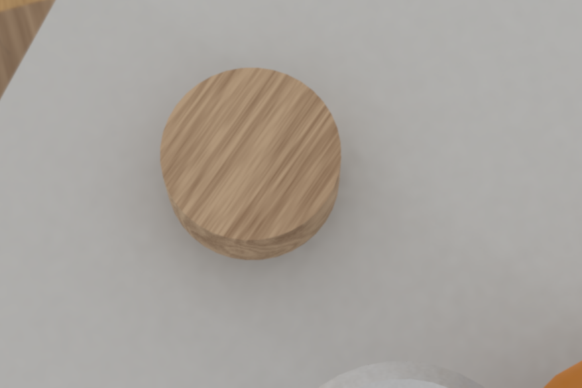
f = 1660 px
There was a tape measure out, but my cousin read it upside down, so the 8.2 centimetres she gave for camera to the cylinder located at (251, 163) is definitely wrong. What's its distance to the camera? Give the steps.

Real size ≈ 4.7 cm
Edge pixels: (160, 163), (340, 163)
Size in pixels = 340 - 160 = 180 px
Depth = focal length * real size / size in pixels = 1660 * 4.7 / 180 = 43.3 cm
